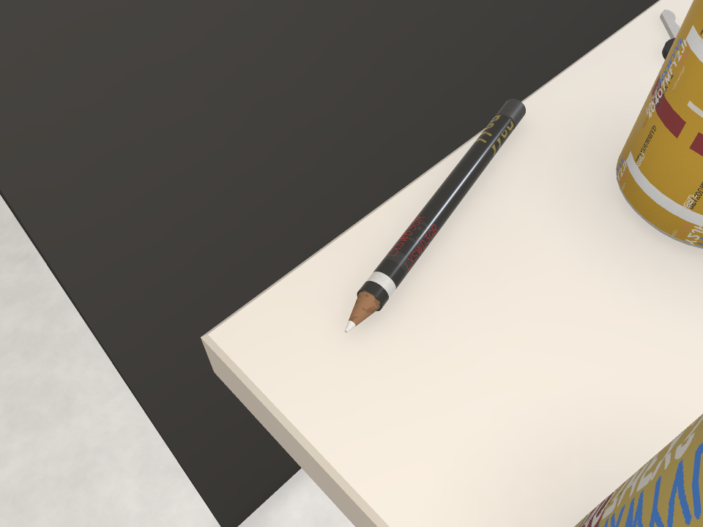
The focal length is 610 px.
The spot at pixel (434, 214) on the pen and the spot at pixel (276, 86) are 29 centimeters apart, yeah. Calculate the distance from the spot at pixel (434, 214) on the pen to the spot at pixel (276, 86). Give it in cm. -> 29 centimeters
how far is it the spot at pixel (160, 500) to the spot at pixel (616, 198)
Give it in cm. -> 102.5 centimeters
